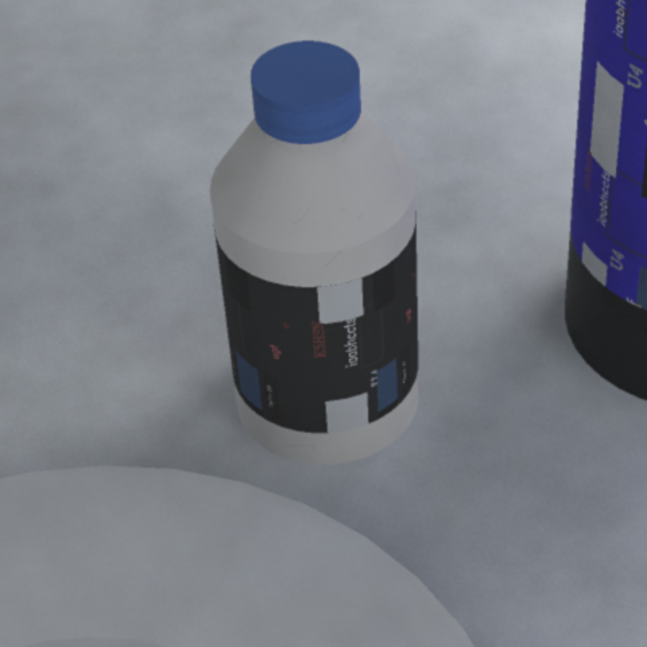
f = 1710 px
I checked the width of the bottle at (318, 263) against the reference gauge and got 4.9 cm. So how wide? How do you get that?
Actual size = 4.9 cm, as given
There's nothing to calculate: the width is 4.9 cm.
